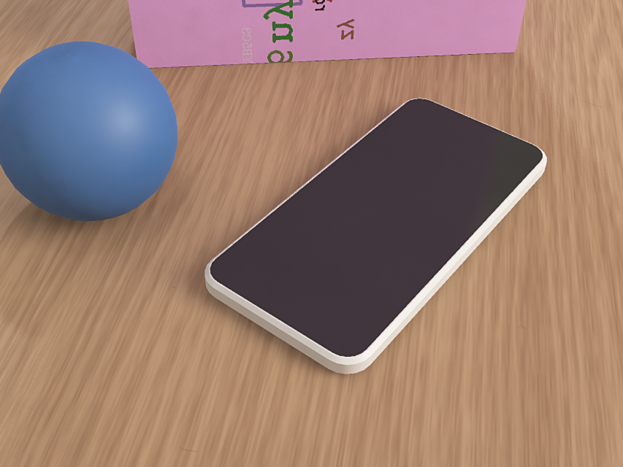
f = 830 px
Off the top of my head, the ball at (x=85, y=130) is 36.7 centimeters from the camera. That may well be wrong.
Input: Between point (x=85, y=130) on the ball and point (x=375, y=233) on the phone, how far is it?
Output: 11.1 centimeters
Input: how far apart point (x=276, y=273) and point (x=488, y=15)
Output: 19 centimeters
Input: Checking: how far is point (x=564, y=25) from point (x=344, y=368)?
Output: 26.2 centimeters
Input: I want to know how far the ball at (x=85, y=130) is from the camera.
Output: 28.2 centimeters
